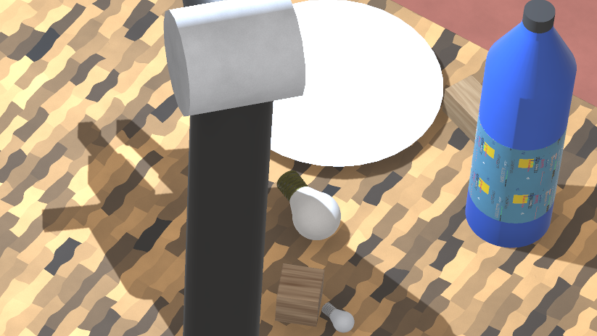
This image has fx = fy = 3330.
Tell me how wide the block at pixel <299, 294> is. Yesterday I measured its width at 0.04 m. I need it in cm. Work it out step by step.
Physical span ~ 4.0 cm, as given
There's nothing to calculate: the width is 4.0 cm.
